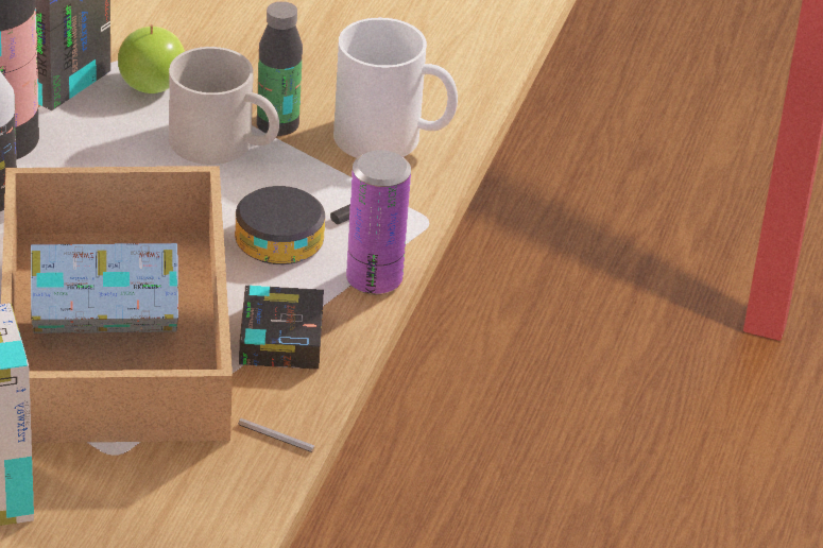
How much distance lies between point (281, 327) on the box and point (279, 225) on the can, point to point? 0.14 m
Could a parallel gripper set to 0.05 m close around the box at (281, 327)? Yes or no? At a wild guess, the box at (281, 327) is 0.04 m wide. no
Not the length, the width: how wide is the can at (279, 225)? 0.08 m
